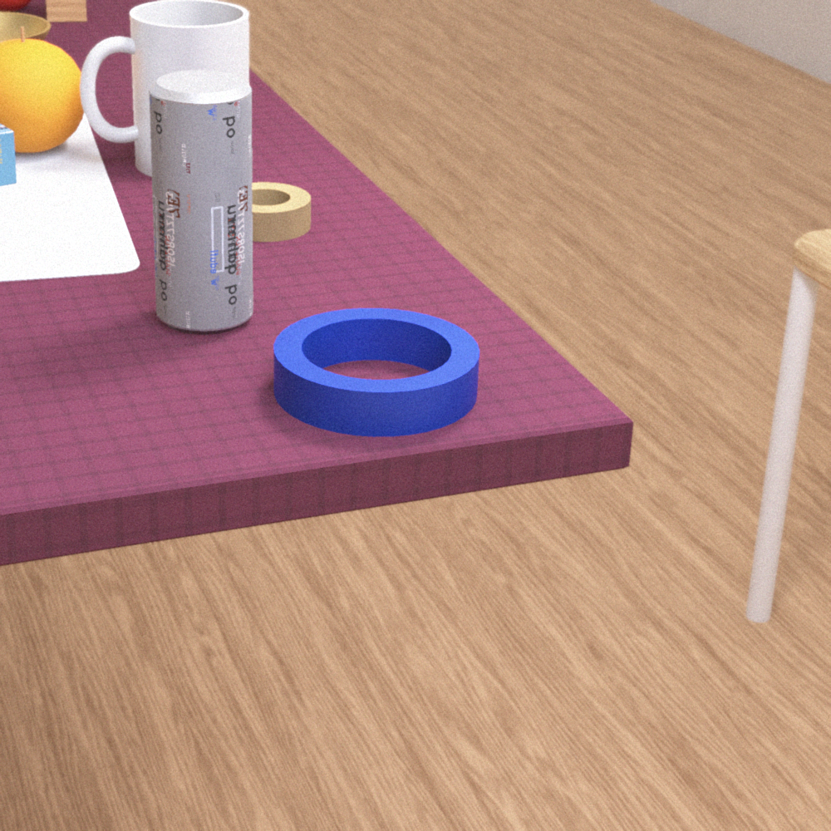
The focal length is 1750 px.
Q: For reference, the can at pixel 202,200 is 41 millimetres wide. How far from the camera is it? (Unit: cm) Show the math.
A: True size ≈ 4.1 cm (your figure)
Edges: (153, 202), (252, 201)
Apparent size = √((252 - 153)² + (202 - 201)²) = 99 px
Depth = focal length × true size / apparent size = 1750 × 4.1 / 99 = 72.5 cm
